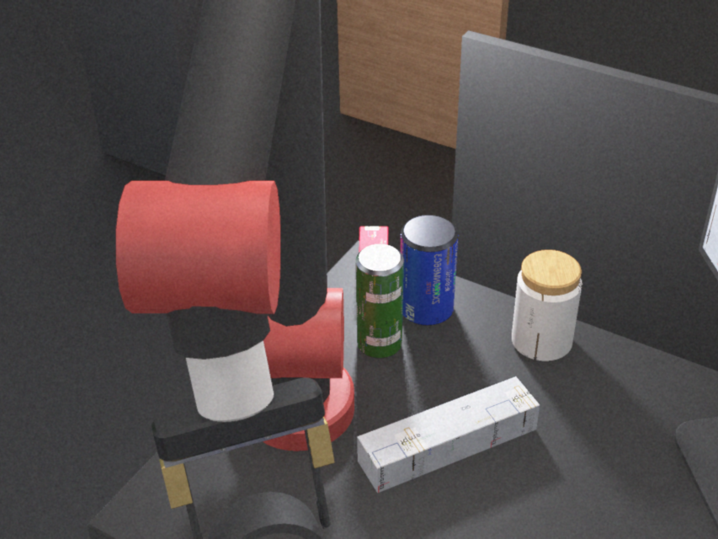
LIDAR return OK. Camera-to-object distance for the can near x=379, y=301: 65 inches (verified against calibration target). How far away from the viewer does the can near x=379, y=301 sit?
The depth of the can near x=379, y=301 is 65 inches.

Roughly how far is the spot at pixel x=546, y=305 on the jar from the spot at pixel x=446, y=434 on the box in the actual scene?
The direct distance between the spot at pixel x=546, y=305 on the jar and the spot at pixel x=446, y=434 on the box works out to 10.4 inches.

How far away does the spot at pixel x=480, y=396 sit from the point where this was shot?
The depth of the spot at pixel x=480, y=396 is 62.9 inches.

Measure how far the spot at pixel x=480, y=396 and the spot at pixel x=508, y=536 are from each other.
The segment joining the spot at pixel x=480, y=396 and the spot at pixel x=508, y=536 has a length of 8.7 inches.

